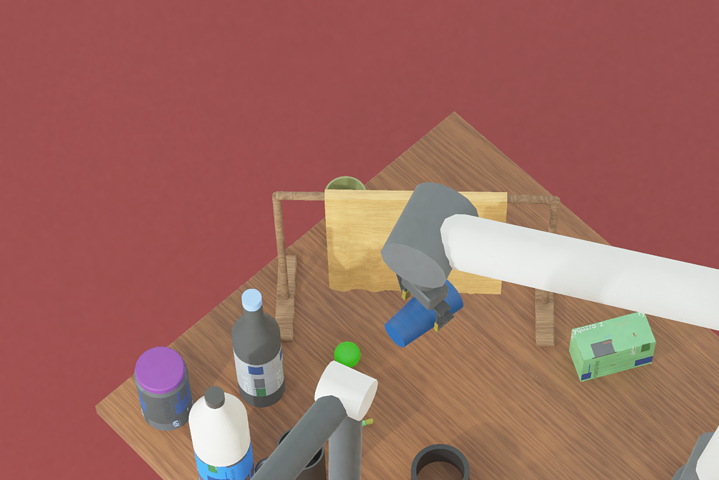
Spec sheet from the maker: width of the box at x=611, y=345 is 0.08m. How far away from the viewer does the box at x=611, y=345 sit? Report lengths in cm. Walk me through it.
True size ≈ 8.0 cm (as stated)
Opposite edges: (605, 320), (619, 371)
Apparent size = √((619 − 605)² + (371 − 320)²) = 53 px
Focal length ≈ 2320 px
Depth = focal length × true size / apparent size = 2320 × 8.0 / 53 = 350.2 cm
